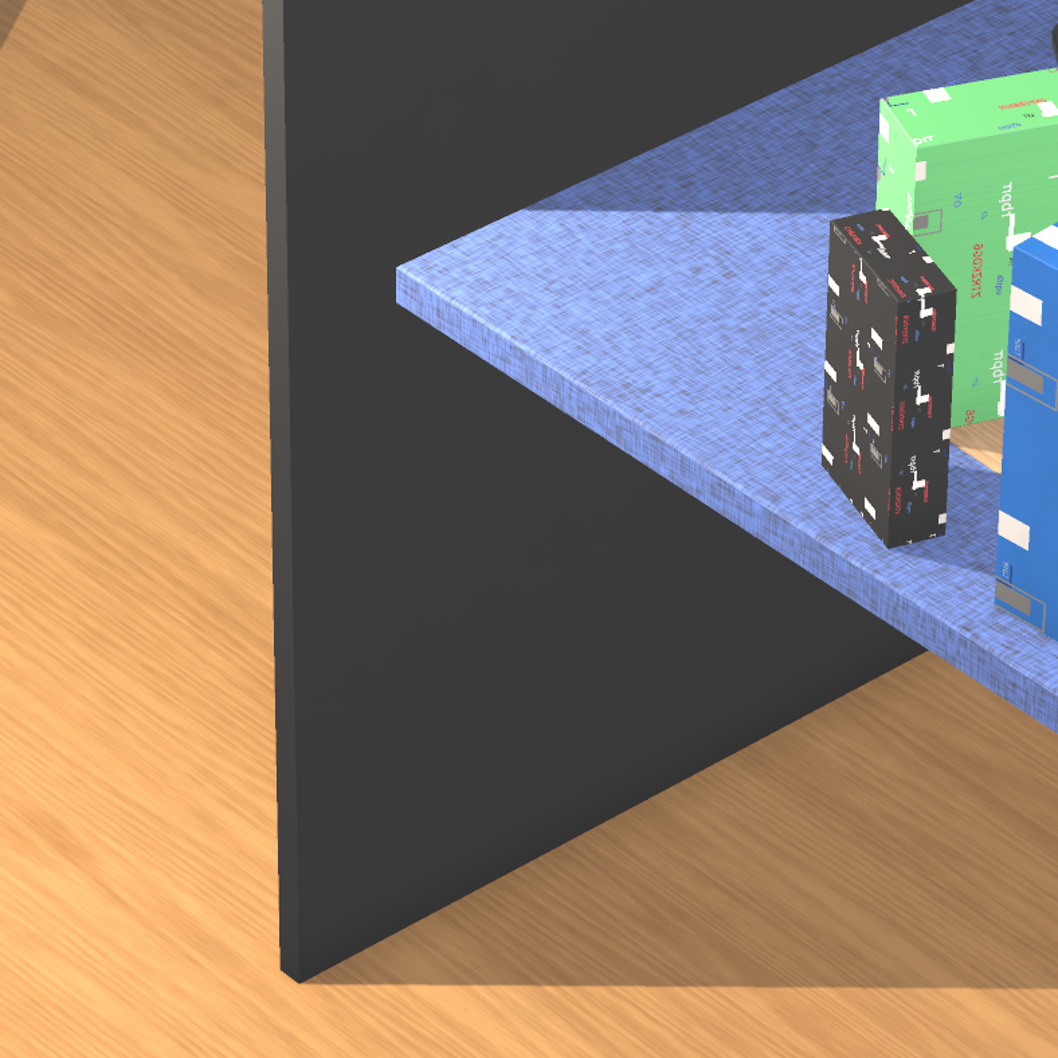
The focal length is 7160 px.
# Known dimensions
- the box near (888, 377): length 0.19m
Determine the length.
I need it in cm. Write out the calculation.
Physical size ≈ 19.0 cm (as stated)
Answer: 19.0 cm
